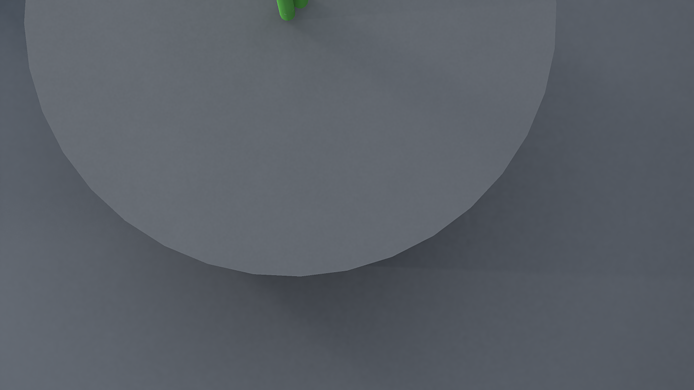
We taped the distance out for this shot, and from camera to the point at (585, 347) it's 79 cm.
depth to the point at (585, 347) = 79 cm
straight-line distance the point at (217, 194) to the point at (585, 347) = 14 cm
